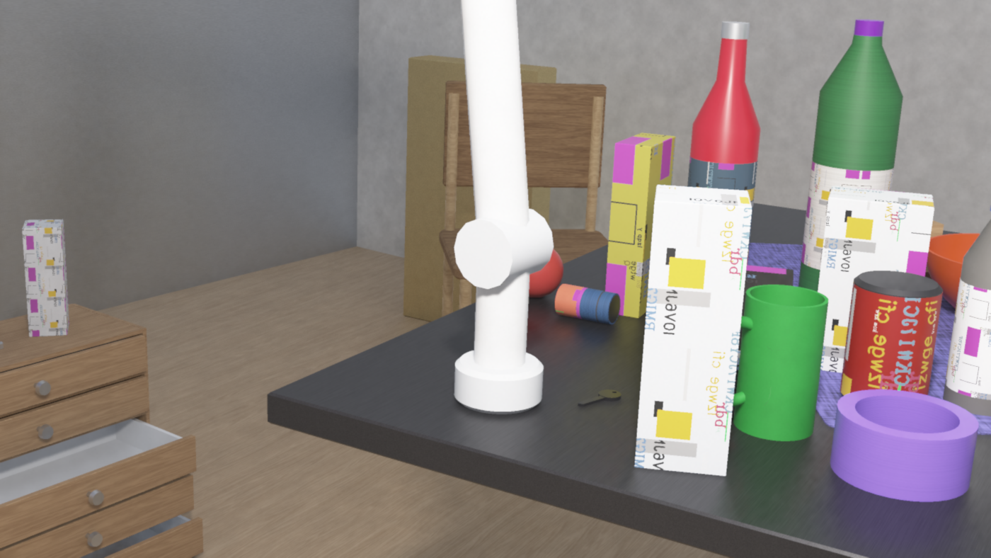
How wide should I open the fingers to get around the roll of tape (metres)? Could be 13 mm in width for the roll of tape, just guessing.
About 0.1 m.
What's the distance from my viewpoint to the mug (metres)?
Maybe 0.973 m.
